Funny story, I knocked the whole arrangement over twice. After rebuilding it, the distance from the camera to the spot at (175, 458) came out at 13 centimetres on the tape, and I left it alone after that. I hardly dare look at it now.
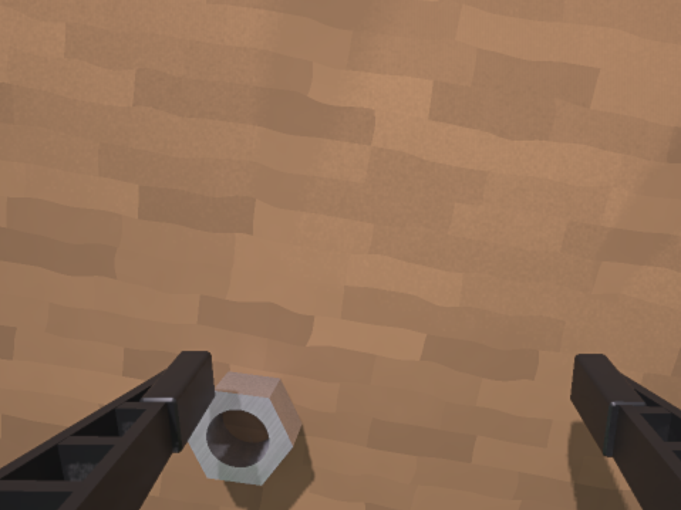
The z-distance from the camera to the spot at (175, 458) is 13 centimetres.
